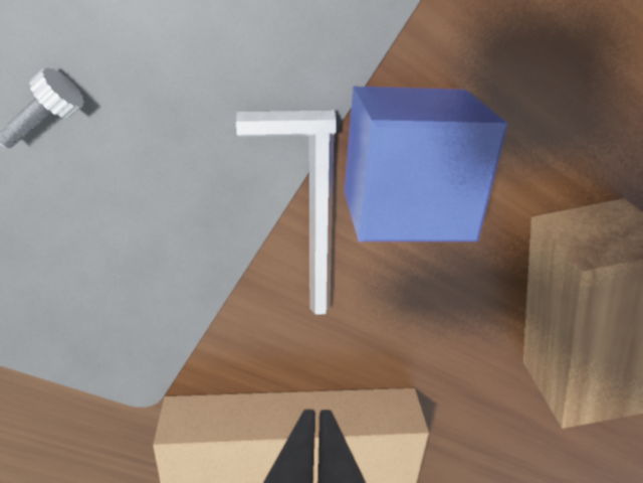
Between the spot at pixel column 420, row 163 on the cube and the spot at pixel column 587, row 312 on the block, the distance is 9 centimetres.
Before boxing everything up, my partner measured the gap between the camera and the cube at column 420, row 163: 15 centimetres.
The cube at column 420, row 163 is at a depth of 15 centimetres.
